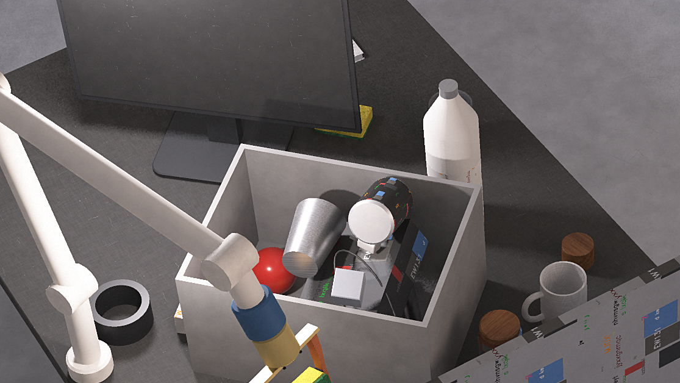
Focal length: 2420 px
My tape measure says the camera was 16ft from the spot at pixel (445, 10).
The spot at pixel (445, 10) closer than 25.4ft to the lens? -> Yes
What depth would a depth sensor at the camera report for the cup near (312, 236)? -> About 11.3ft
